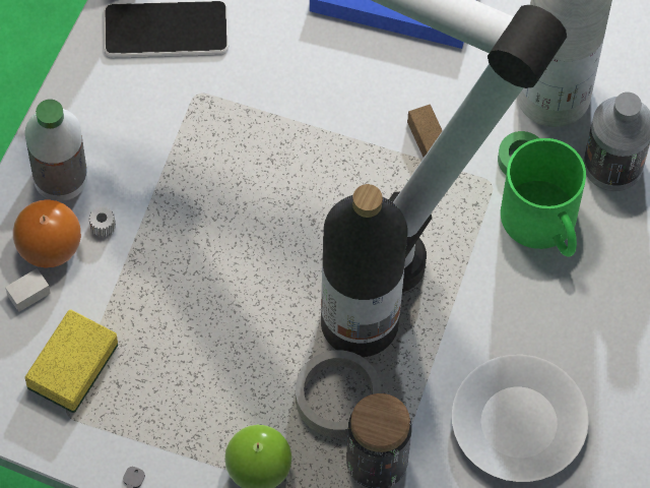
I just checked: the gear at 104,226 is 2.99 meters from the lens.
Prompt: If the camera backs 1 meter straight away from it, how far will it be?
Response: 3.99 meters

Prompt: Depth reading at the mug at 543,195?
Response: 3.03 meters

